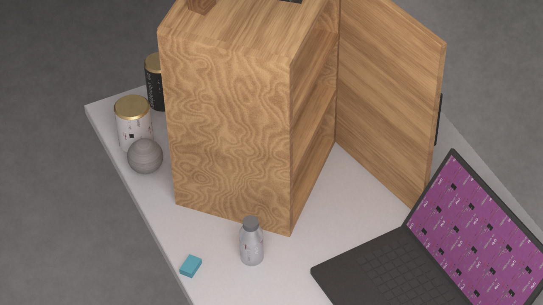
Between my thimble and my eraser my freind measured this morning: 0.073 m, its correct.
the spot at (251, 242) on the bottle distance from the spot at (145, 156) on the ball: 0.3 m
